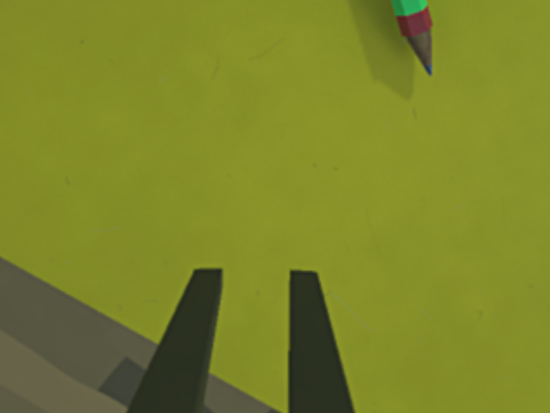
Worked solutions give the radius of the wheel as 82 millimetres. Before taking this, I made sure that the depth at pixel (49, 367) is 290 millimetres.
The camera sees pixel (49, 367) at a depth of 290 millimetres.
